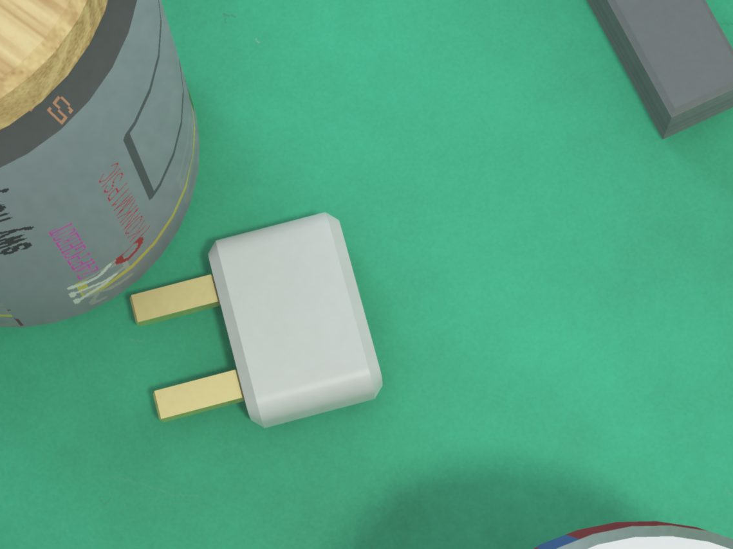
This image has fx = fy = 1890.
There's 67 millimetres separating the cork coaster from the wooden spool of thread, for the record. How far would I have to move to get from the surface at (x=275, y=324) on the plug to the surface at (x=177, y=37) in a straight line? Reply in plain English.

Between the surface at (x=275, y=324) on the plug and the surface at (x=177, y=37), the distance is 78 millimetres.

